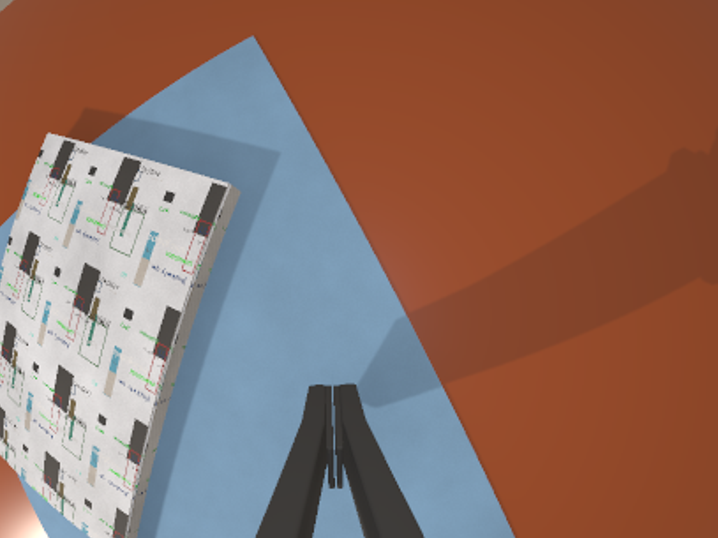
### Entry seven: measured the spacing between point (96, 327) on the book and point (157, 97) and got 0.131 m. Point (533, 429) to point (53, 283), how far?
0.252 m

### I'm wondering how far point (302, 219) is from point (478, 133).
0.091 m

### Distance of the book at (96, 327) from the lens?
0.161 m

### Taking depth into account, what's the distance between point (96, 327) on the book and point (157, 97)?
0.131 m

